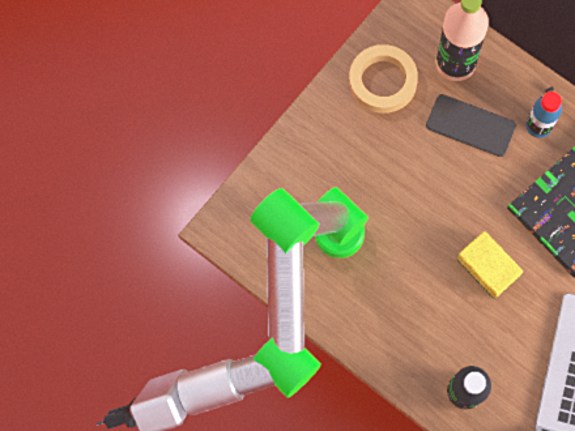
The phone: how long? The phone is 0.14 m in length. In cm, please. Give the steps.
Actual span = 14.0 cm (from the question)
Answer: 14.0 cm
